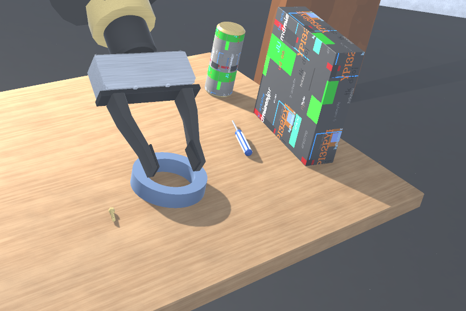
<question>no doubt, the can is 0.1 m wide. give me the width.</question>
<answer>The stated value is 0.1 m.</answer>
